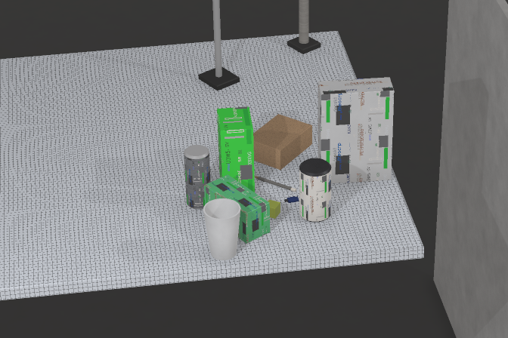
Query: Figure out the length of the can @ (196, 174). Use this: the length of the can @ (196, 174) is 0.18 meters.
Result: 0.18 meters
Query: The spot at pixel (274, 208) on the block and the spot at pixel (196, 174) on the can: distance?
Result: Around 0.23 meters
